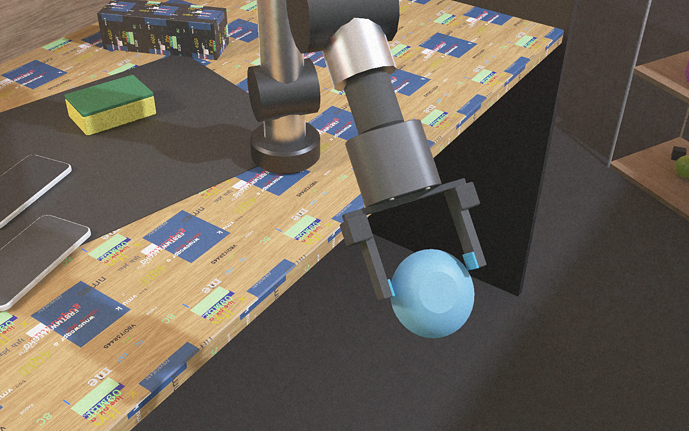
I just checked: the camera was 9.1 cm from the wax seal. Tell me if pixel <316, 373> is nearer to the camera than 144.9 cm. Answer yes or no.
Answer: no
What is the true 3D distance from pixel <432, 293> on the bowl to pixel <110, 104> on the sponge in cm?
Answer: ~69.6 cm
